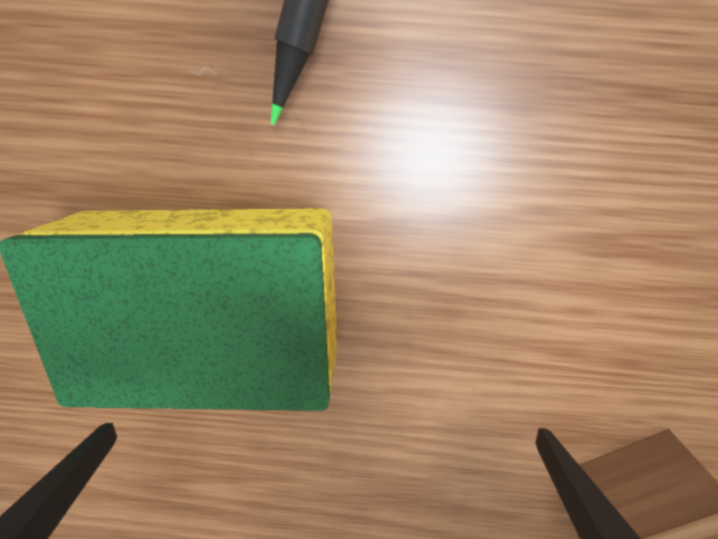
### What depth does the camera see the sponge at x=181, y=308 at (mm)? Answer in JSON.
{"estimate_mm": 108}

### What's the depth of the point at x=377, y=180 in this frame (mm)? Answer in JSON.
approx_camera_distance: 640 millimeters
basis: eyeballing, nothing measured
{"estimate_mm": 127}

